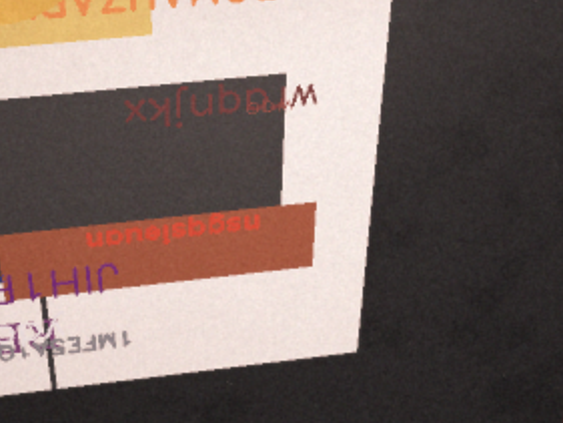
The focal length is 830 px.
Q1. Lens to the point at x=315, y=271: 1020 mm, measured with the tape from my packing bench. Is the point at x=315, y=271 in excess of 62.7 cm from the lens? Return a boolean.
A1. true

